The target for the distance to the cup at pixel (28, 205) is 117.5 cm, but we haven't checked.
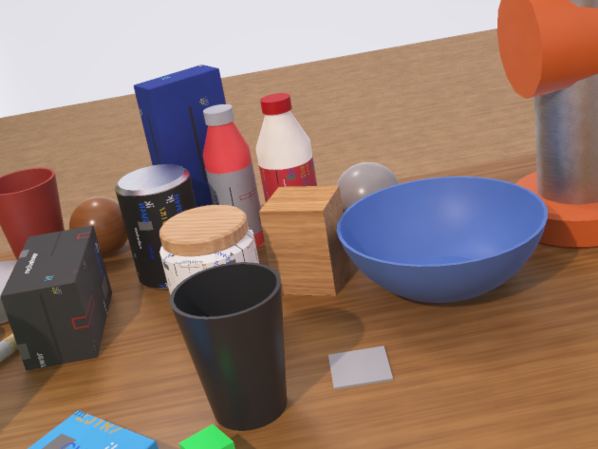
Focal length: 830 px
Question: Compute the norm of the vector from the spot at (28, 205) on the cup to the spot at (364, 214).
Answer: 35.5 cm

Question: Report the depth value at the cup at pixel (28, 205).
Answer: 87 cm

